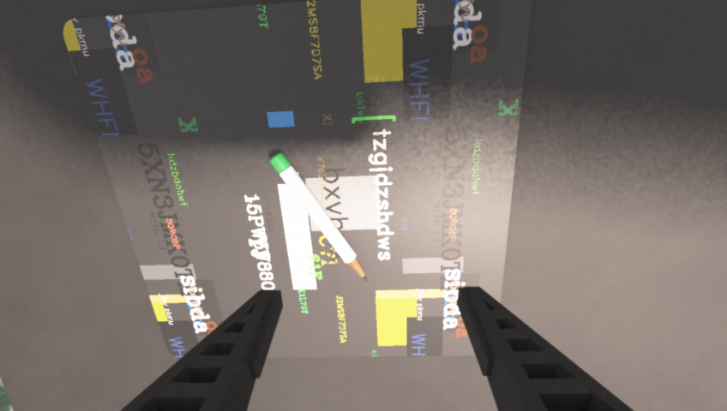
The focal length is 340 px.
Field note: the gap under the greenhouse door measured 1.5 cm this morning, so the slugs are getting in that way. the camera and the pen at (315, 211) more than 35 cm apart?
No.
